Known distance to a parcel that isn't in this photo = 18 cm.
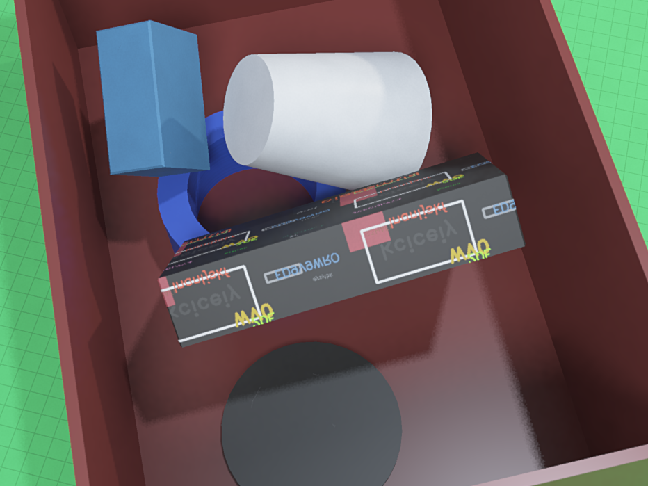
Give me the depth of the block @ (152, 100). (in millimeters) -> 547 millimeters
